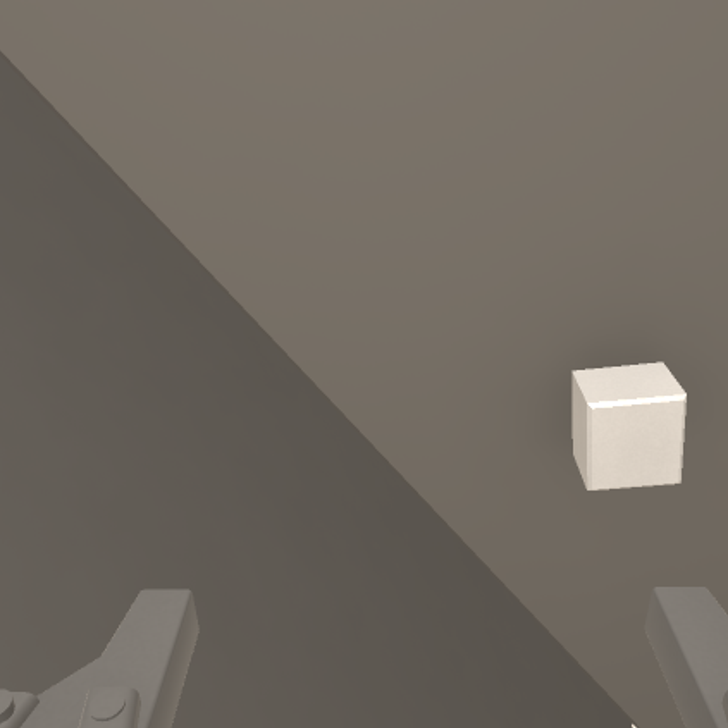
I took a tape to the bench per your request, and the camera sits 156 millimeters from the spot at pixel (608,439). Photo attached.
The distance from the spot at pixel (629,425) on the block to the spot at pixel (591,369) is 18 millimeters.
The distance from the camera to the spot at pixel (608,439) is 156 millimeters.
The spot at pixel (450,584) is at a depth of 588 millimeters.
